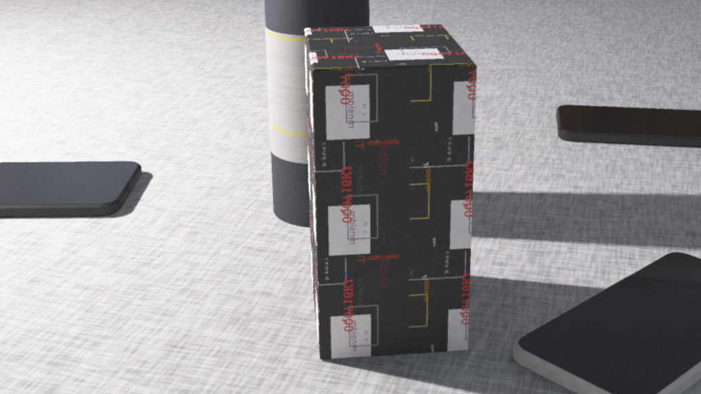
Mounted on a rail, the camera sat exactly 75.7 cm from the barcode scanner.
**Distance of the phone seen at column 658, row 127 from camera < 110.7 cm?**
yes

